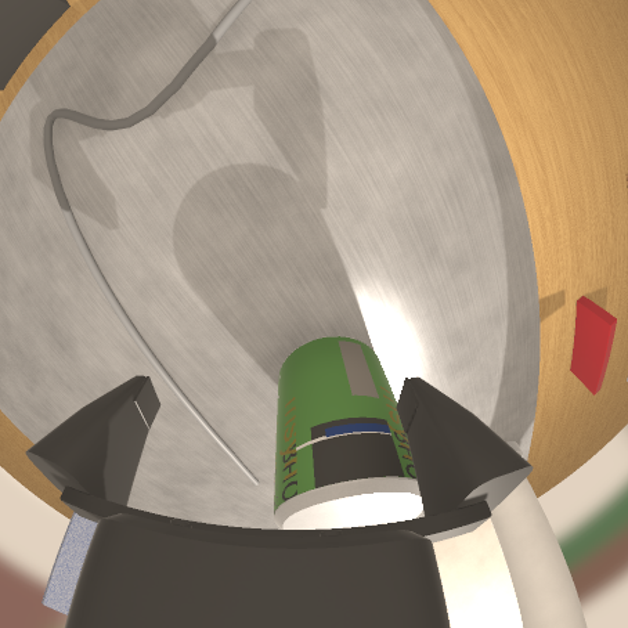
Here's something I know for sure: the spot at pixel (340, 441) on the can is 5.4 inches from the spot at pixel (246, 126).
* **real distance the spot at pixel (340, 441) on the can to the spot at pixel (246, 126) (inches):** 5.4
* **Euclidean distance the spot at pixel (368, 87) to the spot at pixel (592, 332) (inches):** 53.2
